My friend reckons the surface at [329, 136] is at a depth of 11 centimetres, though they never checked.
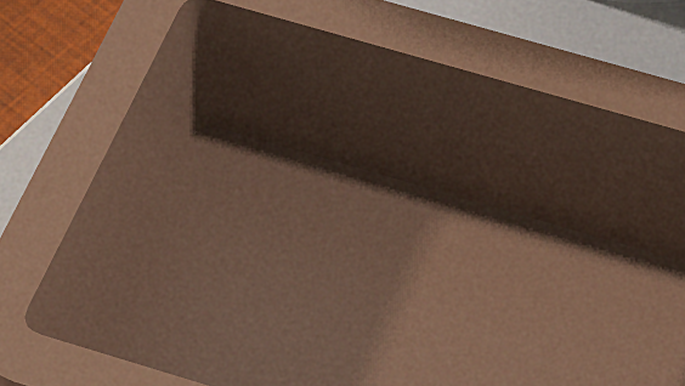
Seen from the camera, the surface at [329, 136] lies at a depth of 44 centimetres.
